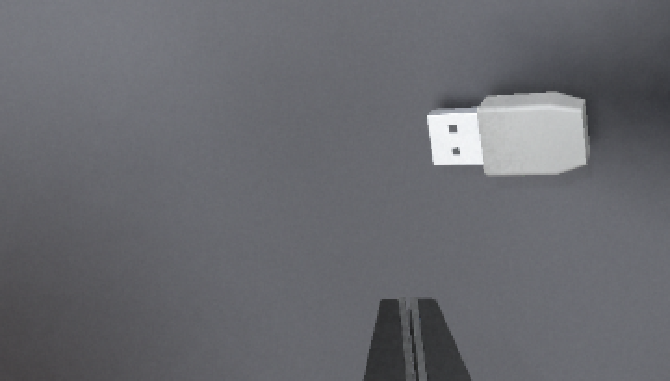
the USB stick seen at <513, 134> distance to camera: 164 millimetres
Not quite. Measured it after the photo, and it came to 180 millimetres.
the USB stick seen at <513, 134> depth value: 180 millimetres
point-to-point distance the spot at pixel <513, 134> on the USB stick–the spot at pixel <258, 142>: 75 millimetres
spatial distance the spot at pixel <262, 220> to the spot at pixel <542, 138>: 89 millimetres
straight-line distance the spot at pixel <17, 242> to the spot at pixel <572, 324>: 186 millimetres
